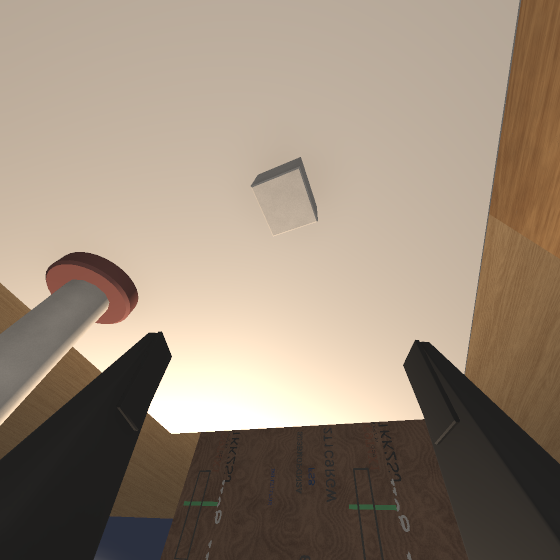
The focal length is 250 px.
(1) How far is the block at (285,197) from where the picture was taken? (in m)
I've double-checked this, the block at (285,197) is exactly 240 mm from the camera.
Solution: 0.24 metres.
